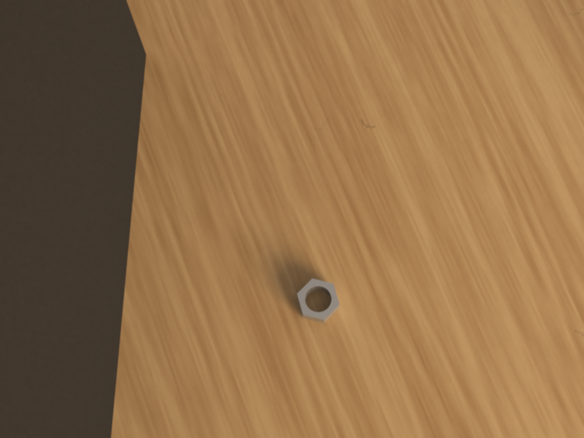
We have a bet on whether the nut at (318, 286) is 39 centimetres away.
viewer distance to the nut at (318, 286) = 32.6 centimetres
